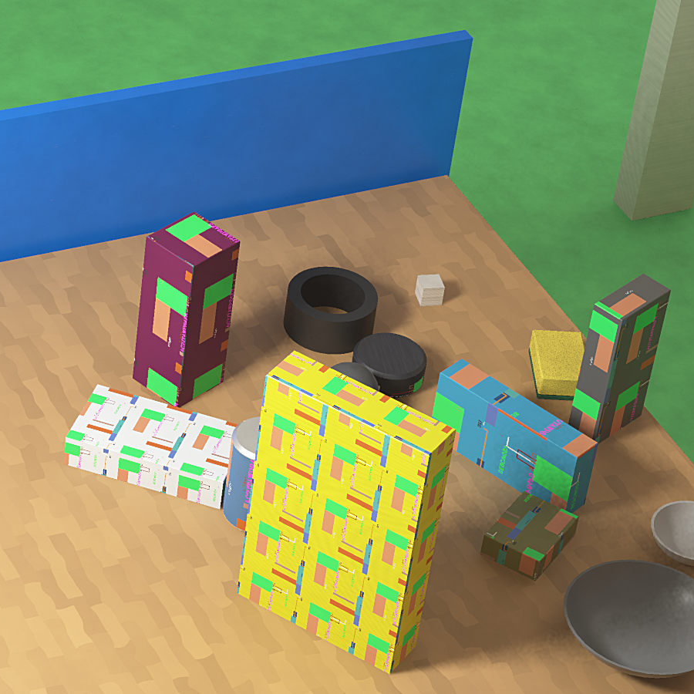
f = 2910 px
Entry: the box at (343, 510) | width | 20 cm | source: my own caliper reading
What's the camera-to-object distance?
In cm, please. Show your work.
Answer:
True size: about 20.0 cm, as given
Endpoints: (250, 495), (437, 530)
Apparent size = sqrt((437 - 250)^2 + (530 - 495)^2) = 190 px
Distance from the camera = focal length * true size / apparent size = 2910 * 20.0 / 190 = 306.3 cm
